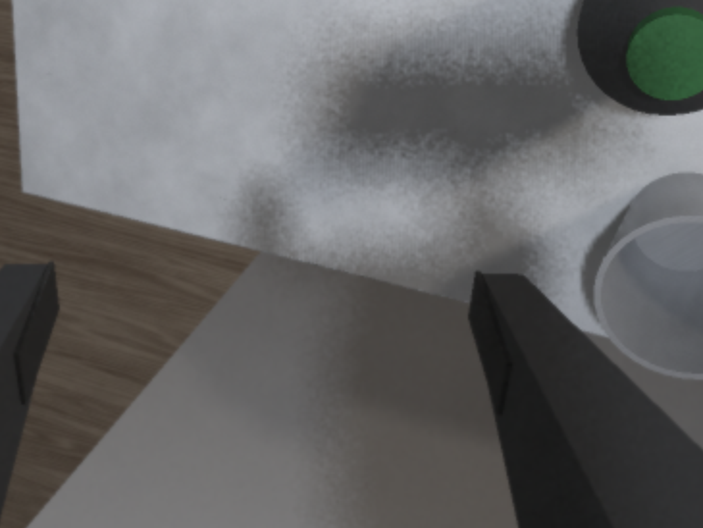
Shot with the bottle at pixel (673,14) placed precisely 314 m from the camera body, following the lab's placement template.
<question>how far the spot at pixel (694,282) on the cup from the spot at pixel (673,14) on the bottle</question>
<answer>Roughly 208 mm in a straight line.</answer>
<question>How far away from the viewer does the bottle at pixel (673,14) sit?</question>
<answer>314 m can't be right. It looks like about 314 mm.</answer>
